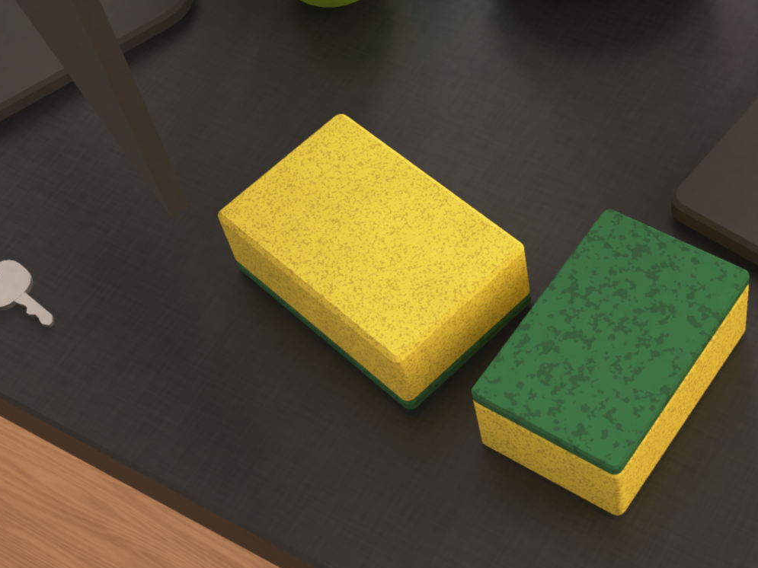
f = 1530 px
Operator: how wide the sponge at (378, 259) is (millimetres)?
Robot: It measures about 79mm.
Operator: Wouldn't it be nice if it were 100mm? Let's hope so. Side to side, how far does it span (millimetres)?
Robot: Somewhere near 79mm.
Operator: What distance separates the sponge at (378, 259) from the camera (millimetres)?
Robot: The sponge at (378, 259) sits about 607mm away.
